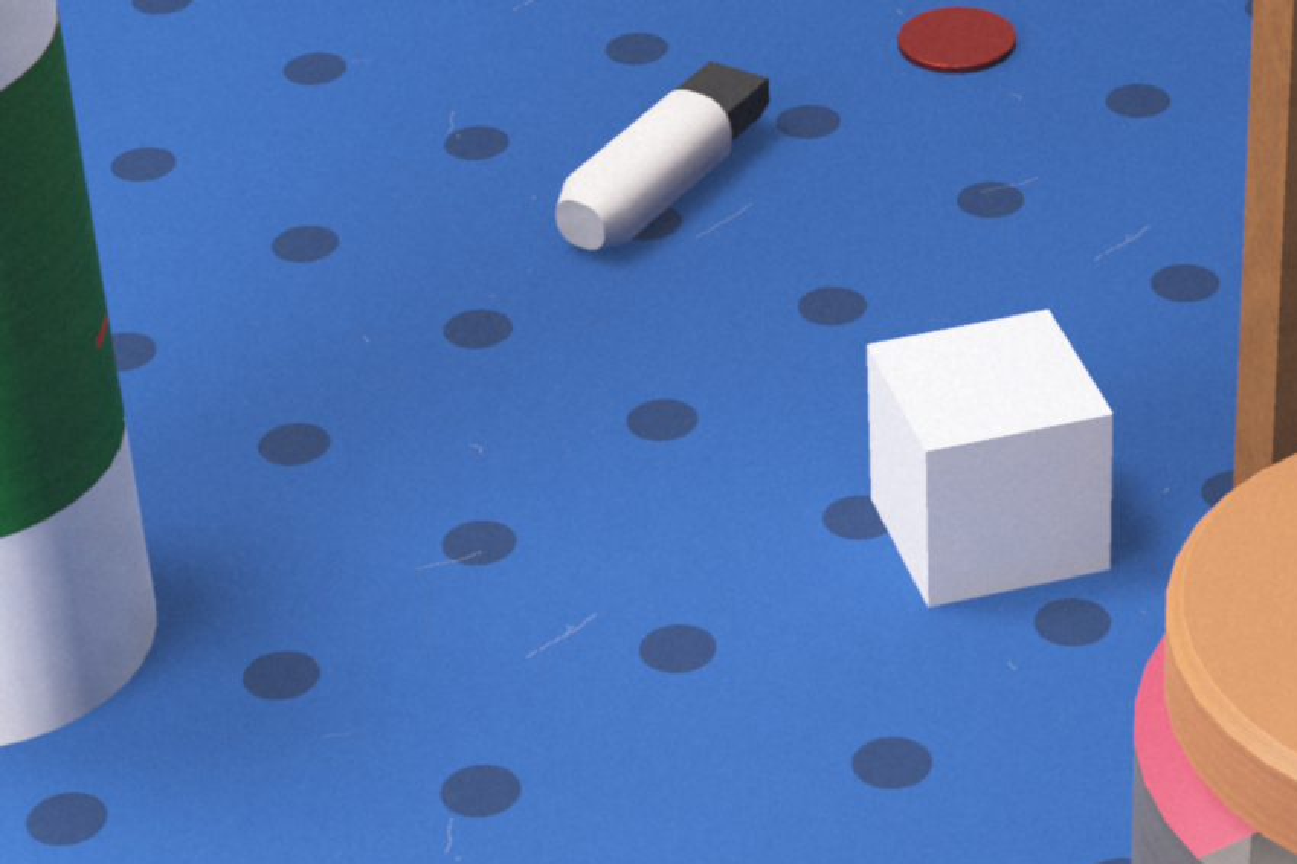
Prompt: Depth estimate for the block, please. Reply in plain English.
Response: The scene depth at the block is 65.9 centimetres.

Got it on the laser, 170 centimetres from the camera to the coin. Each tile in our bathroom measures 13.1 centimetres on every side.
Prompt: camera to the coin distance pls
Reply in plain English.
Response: Along the camera's viewing axis, the coin is 170 centimetres out.

